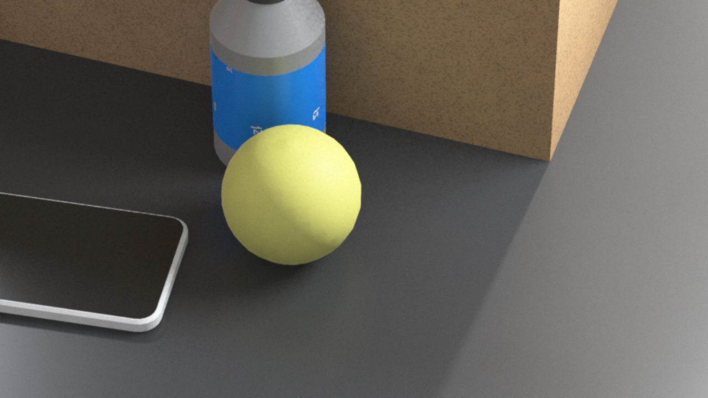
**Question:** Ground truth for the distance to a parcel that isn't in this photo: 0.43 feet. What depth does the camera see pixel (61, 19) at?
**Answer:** 5.2 feet

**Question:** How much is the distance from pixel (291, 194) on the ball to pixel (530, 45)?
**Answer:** 0.5 feet

